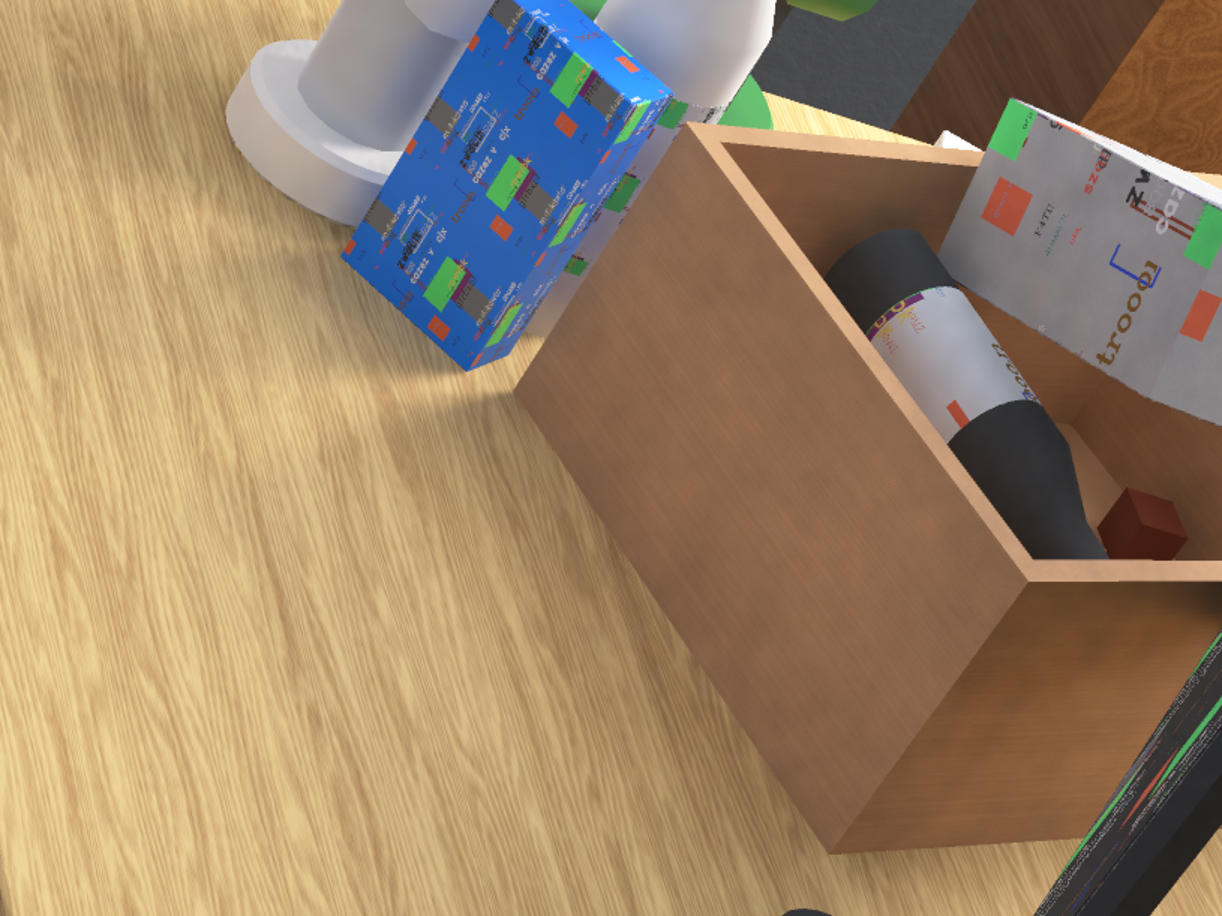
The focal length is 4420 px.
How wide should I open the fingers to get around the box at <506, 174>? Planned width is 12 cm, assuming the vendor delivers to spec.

9 cm wide.

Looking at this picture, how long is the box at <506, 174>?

17 cm.

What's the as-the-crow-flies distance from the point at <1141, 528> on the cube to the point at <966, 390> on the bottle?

Roughly 23 cm.

